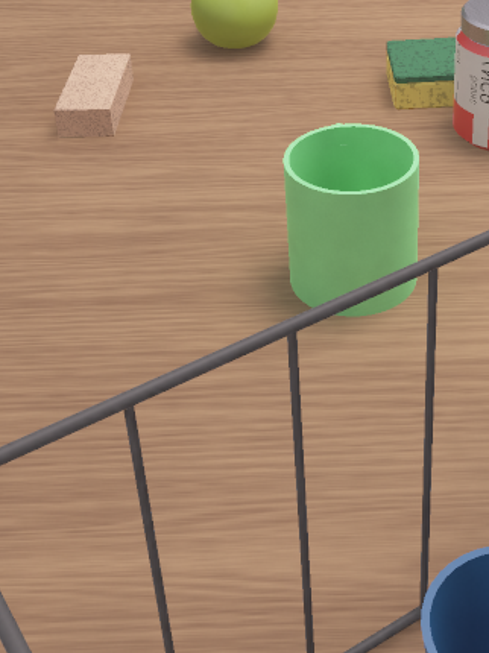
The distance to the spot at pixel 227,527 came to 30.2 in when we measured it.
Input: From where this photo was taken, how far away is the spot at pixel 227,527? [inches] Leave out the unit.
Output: 30.2
